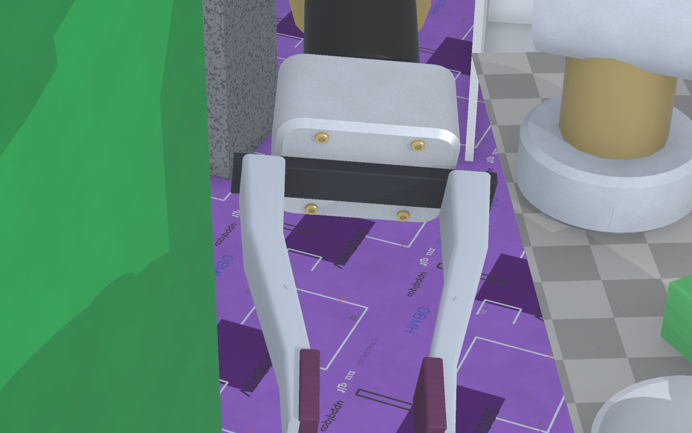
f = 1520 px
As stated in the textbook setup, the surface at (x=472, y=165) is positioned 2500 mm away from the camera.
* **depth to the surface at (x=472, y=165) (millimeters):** 2500
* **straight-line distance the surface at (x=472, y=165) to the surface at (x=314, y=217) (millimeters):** 301
